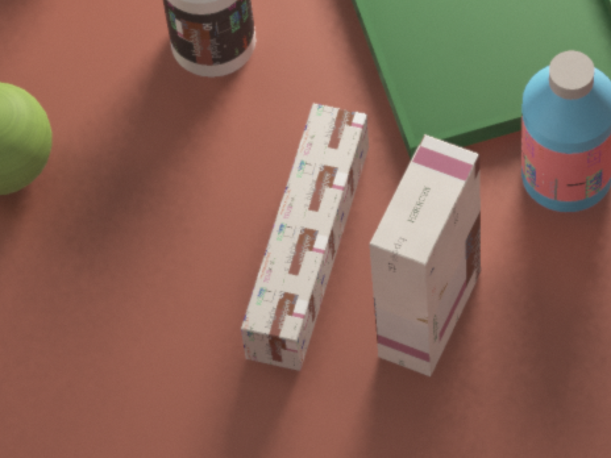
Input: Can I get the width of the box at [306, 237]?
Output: Just about 0.05 meters.
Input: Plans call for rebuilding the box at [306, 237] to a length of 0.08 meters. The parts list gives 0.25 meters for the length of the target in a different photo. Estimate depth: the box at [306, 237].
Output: 1.99 meters, roughly.
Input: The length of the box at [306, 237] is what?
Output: 0.19 meters.
